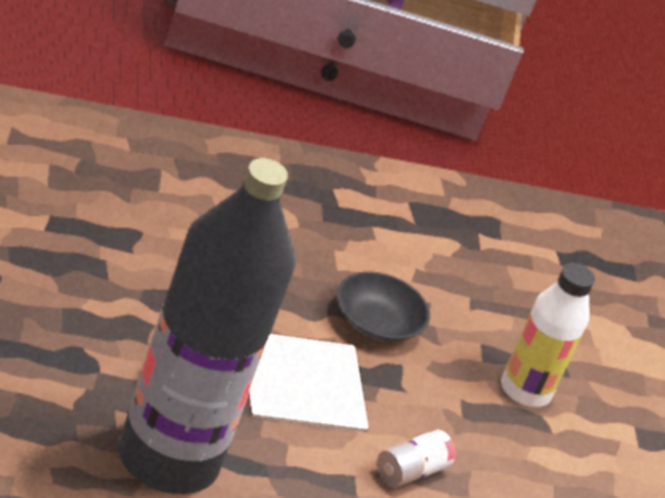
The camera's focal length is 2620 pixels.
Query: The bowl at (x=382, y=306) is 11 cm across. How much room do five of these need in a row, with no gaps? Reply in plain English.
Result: Going by the figure you gave, it's 55 cm.
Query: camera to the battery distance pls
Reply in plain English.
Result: Relative to the camera, the battery sits at a depth of 286 cm.
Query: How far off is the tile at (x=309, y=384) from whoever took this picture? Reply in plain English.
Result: The tile at (x=309, y=384) is at a depth of 296 cm.
